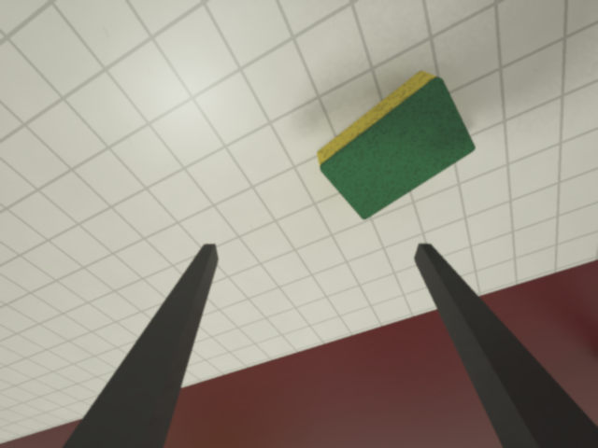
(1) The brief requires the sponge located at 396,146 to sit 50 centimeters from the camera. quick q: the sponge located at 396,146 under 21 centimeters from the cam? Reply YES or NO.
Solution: YES
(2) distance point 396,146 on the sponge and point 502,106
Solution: Approximately 8.6 centimeters.
